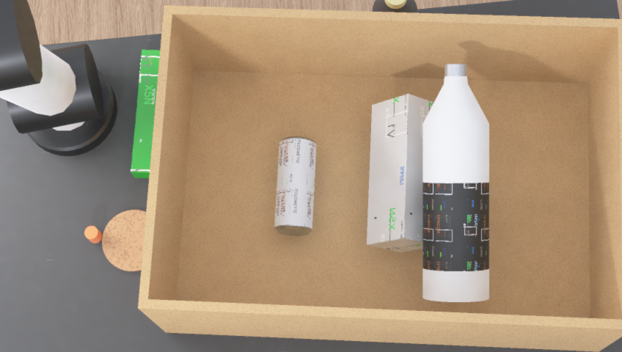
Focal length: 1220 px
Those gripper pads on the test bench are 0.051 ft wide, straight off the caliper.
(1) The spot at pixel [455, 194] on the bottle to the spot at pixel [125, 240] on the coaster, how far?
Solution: 1.6 ft
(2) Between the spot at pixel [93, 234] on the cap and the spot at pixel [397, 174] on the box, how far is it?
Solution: 1.4 ft
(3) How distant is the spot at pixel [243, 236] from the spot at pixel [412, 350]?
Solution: 0.9 ft
